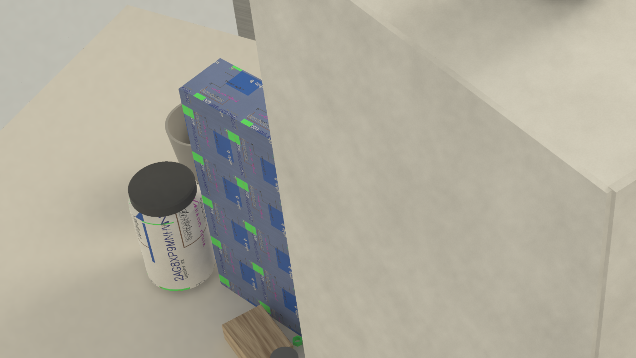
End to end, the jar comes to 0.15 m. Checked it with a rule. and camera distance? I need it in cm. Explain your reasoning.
Physical size ≈ 15.0 cm, as given
Edge pixels: (156, 162), (185, 290)
Size in the image = √((185 - 156)² + (290 - 162)²) = 131 px
Focal length ≈ 1270 px
Depth = focal length × physical size / size in the image = 1270 × 15.0 / 131 = 145.4 cm
